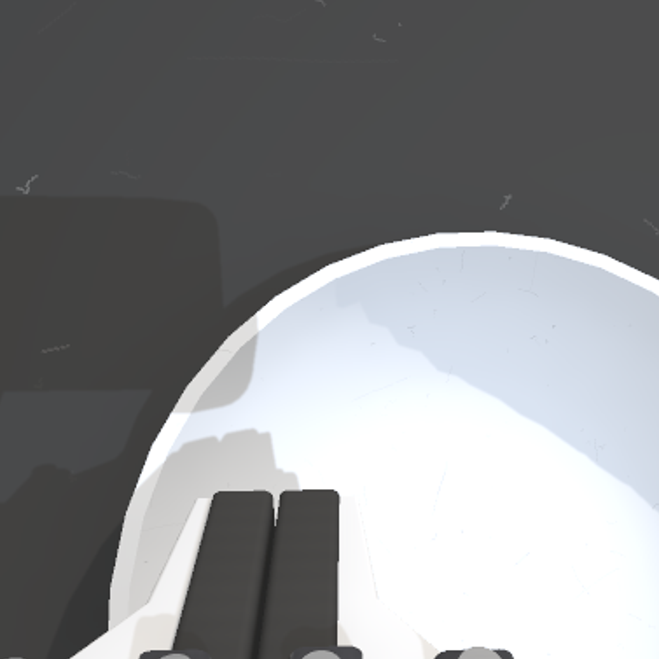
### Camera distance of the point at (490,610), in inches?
Roughly 5.1 inches from the viewpoint.

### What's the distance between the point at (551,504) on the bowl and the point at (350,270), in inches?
2.6 inches or so.

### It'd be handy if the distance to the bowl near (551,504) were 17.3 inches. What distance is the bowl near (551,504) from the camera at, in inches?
I'd estimate 5.3 inches.

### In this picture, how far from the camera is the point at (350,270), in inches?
Roughly 4.8 inches.

